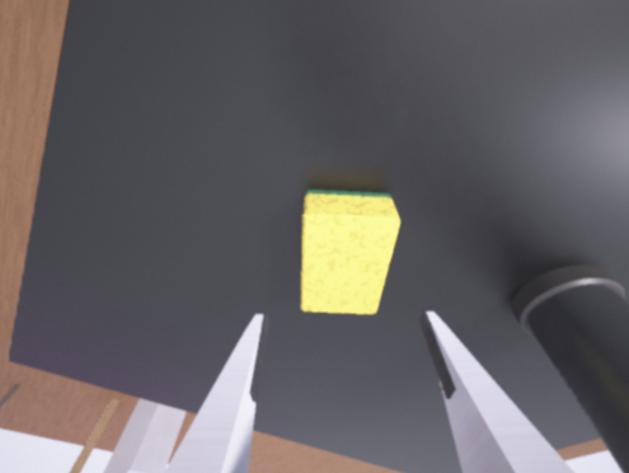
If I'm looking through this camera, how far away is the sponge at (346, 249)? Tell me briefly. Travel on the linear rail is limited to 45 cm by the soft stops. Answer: The depth of the sponge at (346, 249) is 20.8 cm.
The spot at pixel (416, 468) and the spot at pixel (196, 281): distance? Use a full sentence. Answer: The 3D distance between the spot at pixel (416, 468) and the spot at pixel (196, 281) comes to 67.9 cm.
